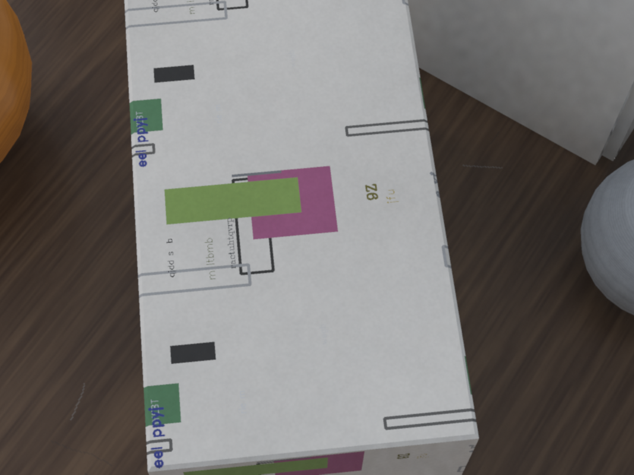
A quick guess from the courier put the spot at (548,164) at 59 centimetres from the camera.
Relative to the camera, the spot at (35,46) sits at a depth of 36 centimetres.
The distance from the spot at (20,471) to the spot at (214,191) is 10 centimetres.
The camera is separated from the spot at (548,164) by 35 centimetres.
